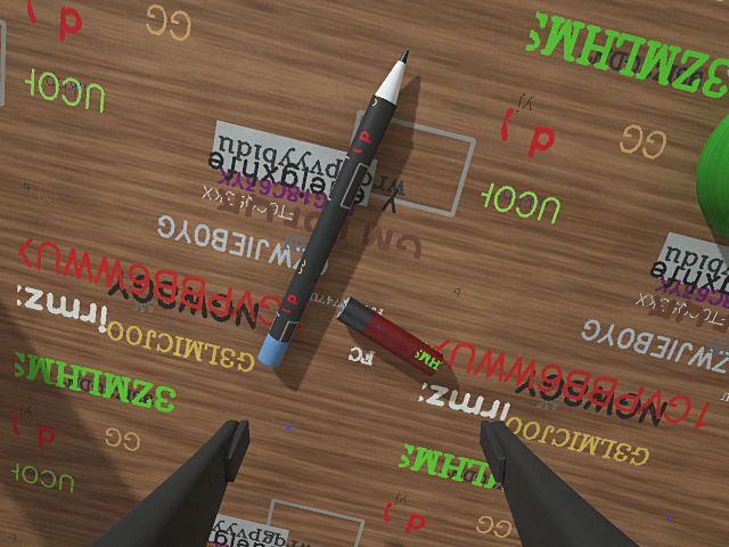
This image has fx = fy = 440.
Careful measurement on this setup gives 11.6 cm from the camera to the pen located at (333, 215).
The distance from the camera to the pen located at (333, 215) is 11.6 cm.
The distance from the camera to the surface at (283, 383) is 13.7 cm.
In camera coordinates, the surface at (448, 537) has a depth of 14.8 cm.
